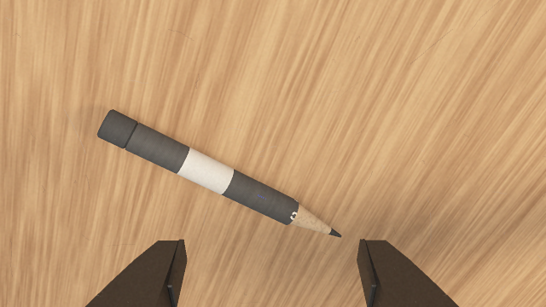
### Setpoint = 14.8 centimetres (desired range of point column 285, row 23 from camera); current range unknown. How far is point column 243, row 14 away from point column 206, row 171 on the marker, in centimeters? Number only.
8.1

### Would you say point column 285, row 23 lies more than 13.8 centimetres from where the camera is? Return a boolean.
true

